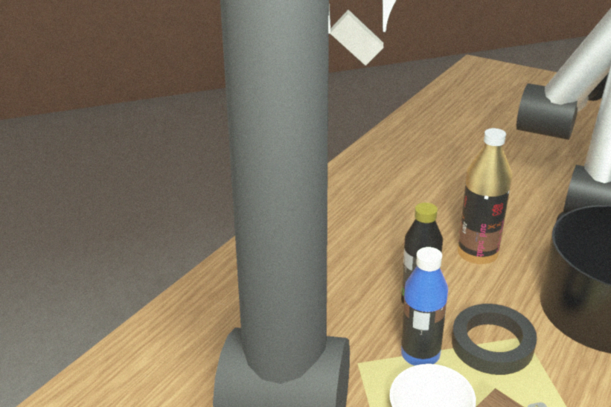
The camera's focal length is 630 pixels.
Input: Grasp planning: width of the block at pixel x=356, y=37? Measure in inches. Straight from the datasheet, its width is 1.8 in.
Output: 1.8 in
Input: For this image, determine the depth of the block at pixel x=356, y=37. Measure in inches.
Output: 40.5 in
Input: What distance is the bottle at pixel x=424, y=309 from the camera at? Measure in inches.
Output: 34.2 in
